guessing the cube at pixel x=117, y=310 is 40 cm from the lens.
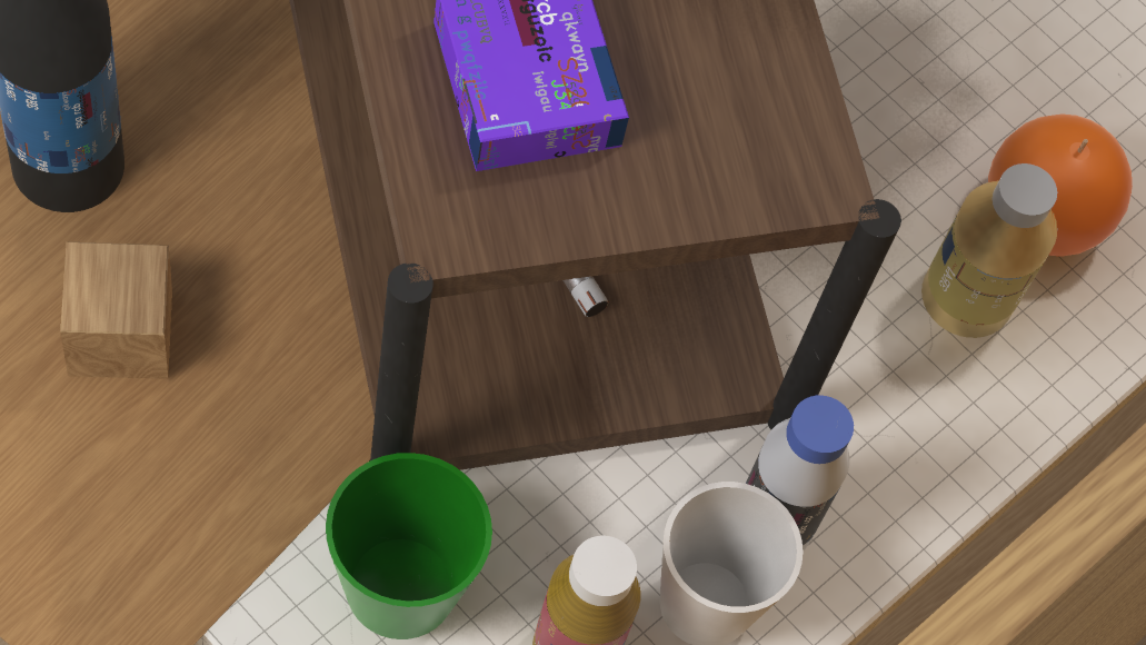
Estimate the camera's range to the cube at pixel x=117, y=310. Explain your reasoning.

Real size ≈ 5.3 cm
Endpoints: (62, 308), (170, 312)
Apparent size = √((170 − 62)² + (312 − 308)²) = 108 px
Focal length ≈ 2380 px
Depth = focal length × real size ÷ apparent size = 2380 × 5.3 ÷ 108 = 116.8 cm
